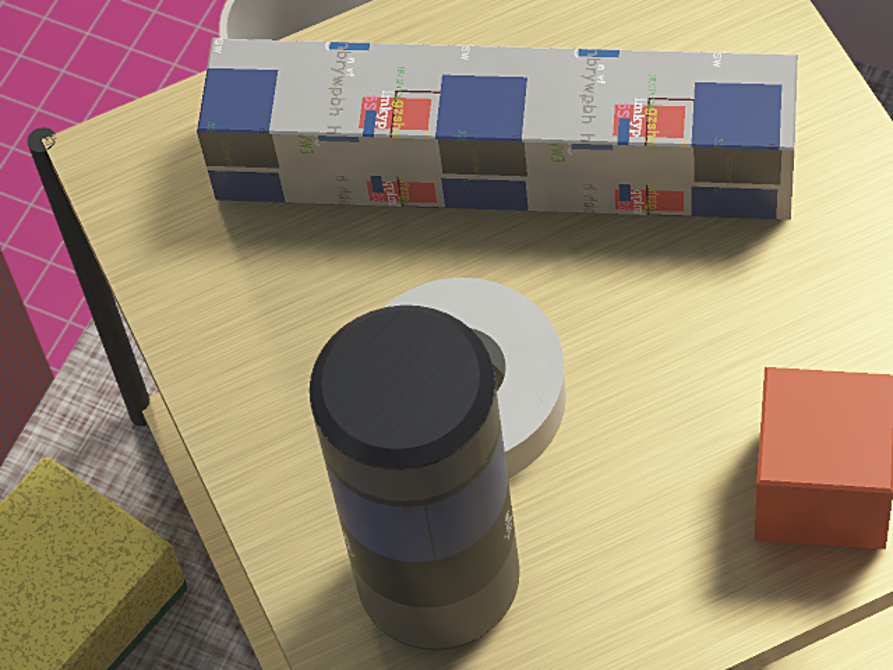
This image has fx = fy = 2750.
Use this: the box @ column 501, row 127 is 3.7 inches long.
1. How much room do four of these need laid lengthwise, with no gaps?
14.8 inches
